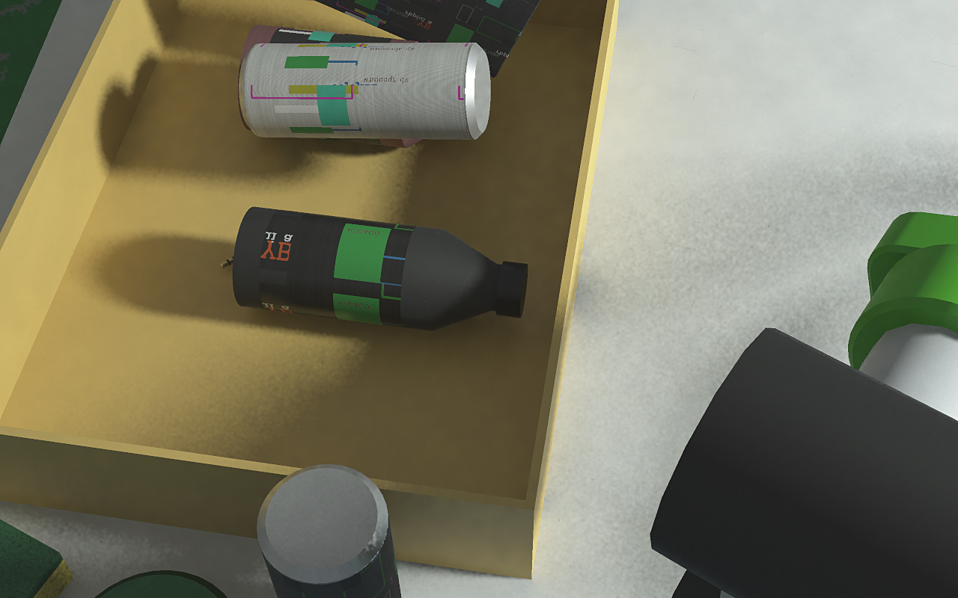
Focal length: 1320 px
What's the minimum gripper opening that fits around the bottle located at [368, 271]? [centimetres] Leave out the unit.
5.5
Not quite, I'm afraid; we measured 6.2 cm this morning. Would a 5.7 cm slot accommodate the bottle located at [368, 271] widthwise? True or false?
false
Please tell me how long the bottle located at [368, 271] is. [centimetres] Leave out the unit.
17.8
